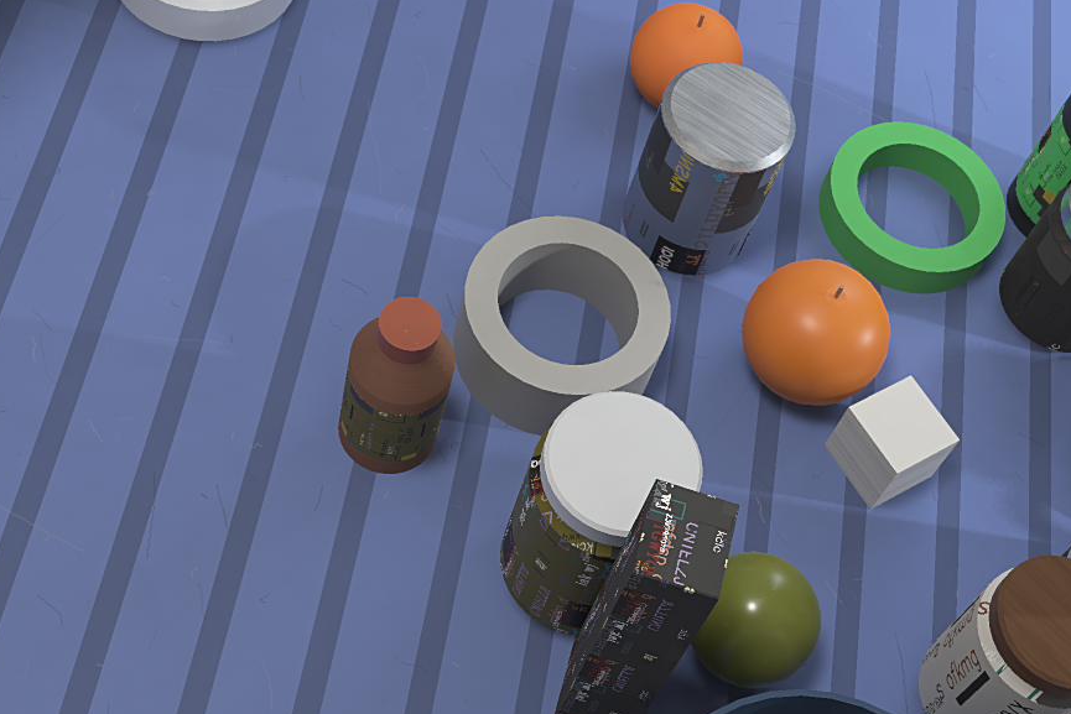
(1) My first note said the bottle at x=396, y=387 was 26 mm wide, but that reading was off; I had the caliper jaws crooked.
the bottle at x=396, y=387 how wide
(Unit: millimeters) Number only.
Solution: 49
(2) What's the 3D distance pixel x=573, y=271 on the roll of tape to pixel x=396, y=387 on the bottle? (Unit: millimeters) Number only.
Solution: 165
